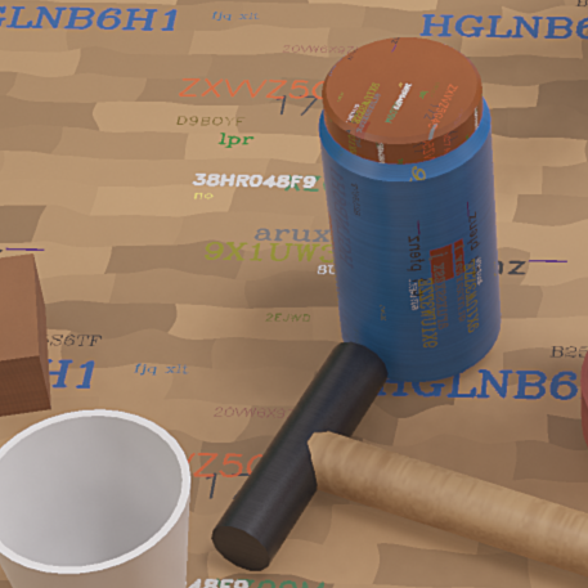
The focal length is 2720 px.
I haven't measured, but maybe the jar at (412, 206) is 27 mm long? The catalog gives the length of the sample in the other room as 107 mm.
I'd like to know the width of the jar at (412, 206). Something like 69 mm.
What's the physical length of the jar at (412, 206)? Around 154 mm, longest side.
